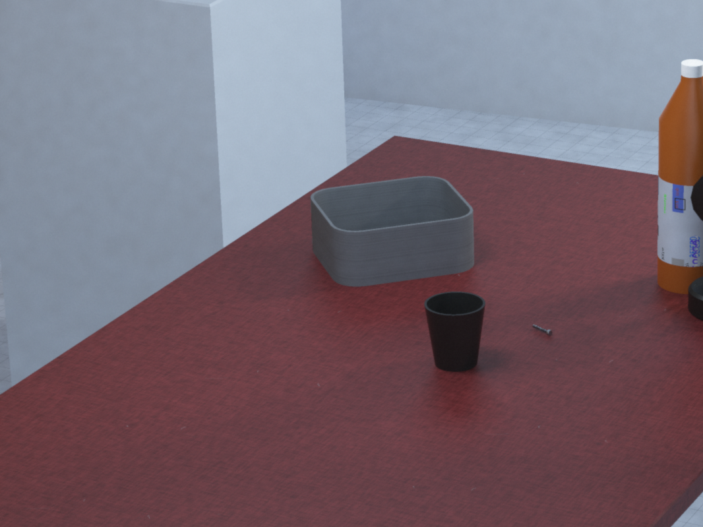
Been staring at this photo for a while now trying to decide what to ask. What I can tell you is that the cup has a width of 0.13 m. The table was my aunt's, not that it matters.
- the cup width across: 0.13 m
